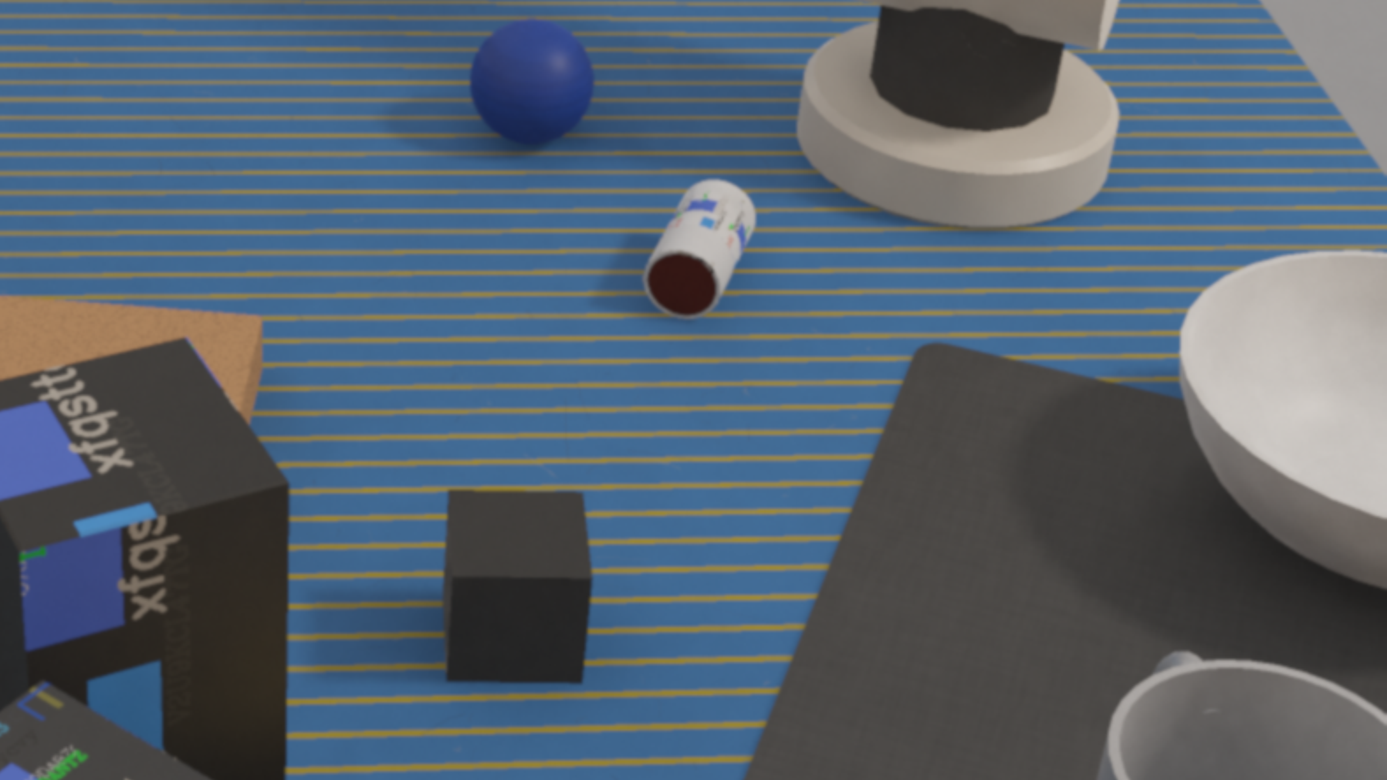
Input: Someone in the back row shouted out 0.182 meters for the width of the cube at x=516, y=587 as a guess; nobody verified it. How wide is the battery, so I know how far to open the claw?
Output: 0.032 meters
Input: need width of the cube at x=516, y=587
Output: 0.049 meters
